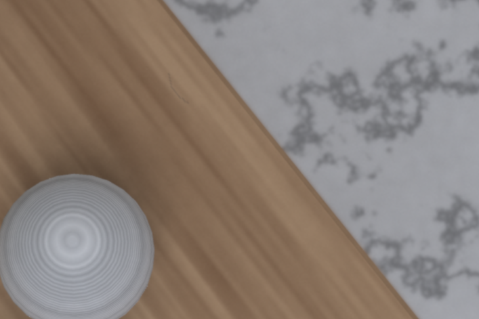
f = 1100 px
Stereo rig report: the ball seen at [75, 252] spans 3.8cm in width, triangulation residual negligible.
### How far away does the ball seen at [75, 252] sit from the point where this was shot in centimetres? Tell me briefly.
Depth: 25.5cm.

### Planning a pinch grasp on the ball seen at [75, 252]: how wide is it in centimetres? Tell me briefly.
3.8cm, as you mentioned.

